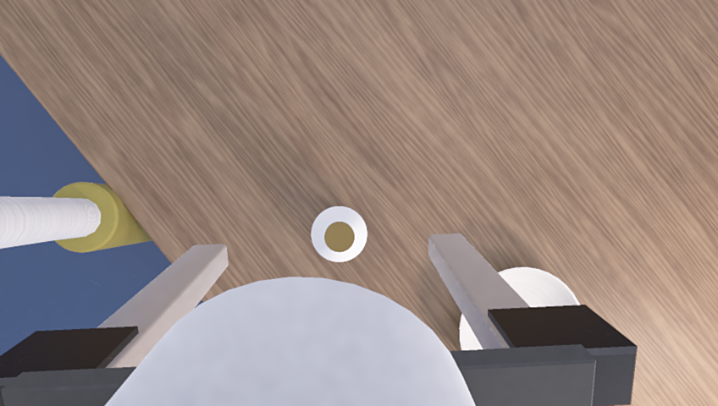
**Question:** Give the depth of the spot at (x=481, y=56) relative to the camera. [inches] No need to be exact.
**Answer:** 23 inches.

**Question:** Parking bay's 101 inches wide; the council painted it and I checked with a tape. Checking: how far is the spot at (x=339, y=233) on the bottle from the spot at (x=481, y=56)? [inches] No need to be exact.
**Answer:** 14 inches.

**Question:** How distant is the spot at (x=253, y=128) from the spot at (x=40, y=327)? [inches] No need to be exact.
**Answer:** 40 inches.

